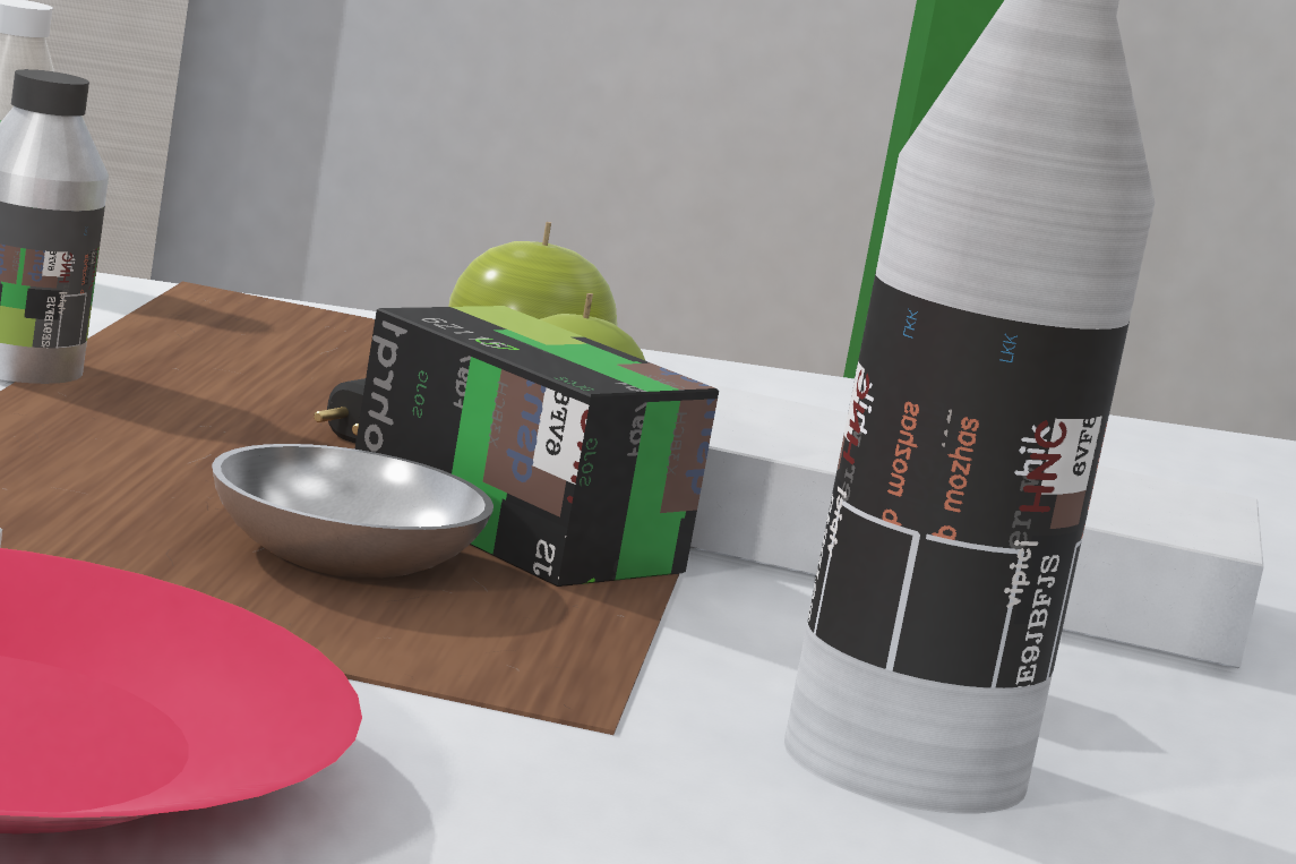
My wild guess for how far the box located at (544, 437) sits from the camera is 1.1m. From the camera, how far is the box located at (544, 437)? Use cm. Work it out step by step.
Actual size: about 13.5 cm
Endpoints: (365, 382), (697, 510)
Size in pixels = sqrt((697 - 365)^2 + (510 - 382)^2) = 356 px
Focal length: about 2930 px
Depth = focal length * actual size / size in pixels = 2930 * 13.5 / 356 = 111.1 cm
